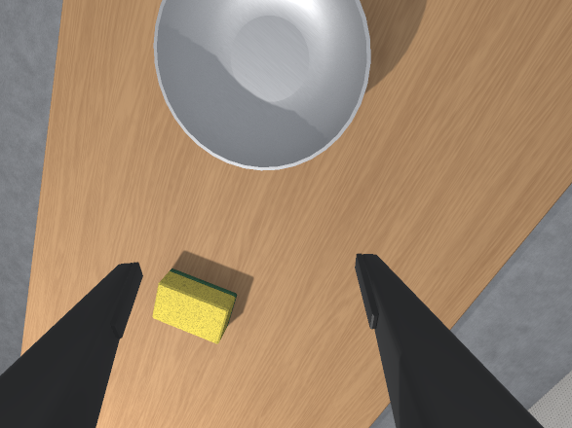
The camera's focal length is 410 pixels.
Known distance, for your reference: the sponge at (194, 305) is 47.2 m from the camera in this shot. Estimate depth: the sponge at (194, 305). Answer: 47.2 m can't be right. It looks like about 47.2 centimeters.
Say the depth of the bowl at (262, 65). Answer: 37.6 centimeters, roughly.
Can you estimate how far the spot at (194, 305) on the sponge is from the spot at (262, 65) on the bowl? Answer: 27.7 centimeters
